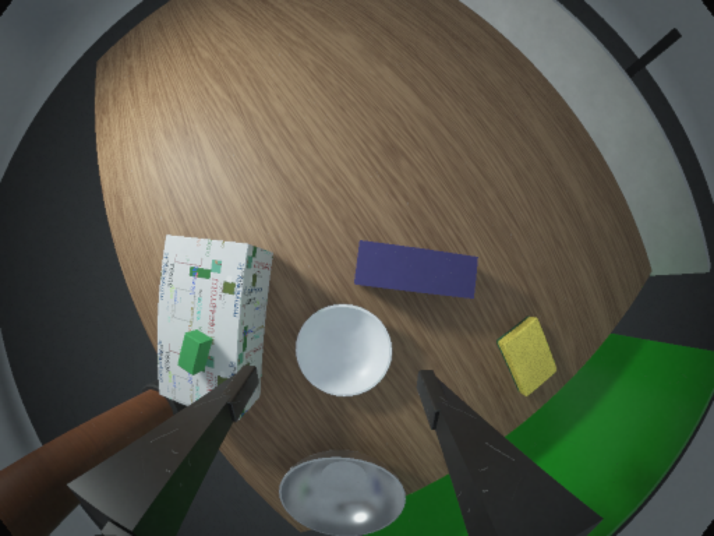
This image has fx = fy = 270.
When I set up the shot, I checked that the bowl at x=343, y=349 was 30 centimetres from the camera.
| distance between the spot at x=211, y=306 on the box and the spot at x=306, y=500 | 29 centimetres |
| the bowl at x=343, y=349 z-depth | 30 centimetres |
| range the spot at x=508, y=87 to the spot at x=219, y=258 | 47.5 centimetres |
